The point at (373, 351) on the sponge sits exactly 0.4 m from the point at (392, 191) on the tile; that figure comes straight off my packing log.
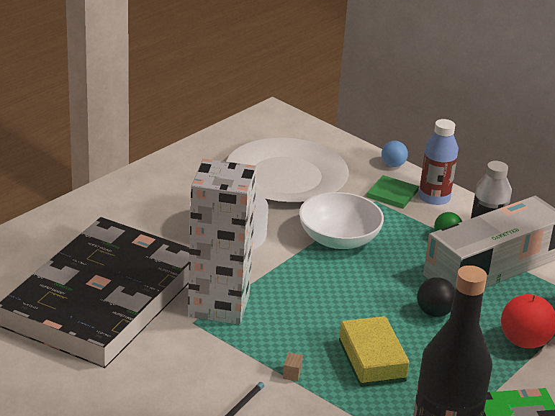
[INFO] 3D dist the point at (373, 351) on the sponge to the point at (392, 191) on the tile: 0.4 m
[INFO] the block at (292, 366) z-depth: 1.5 m
